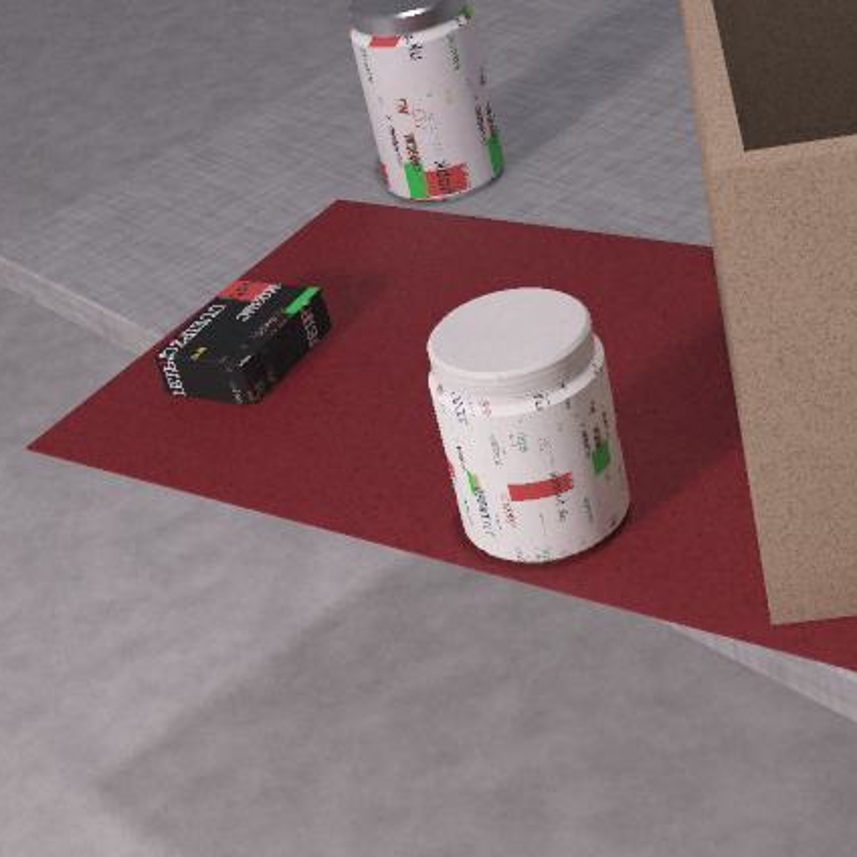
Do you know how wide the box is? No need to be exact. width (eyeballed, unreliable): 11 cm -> around 10 cm
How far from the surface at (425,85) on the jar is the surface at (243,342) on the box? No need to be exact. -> around 23 cm
